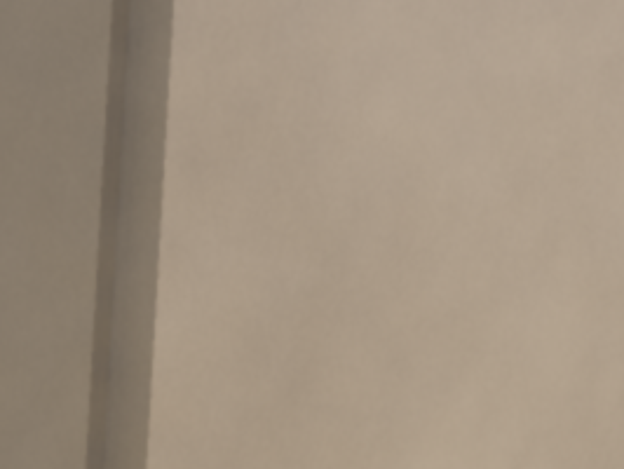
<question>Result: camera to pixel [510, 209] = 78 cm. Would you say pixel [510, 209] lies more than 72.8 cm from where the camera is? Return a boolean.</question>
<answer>True</answer>
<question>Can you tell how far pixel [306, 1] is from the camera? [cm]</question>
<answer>73.1</answer>
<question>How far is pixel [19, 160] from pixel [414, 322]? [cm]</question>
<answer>8.3</answer>
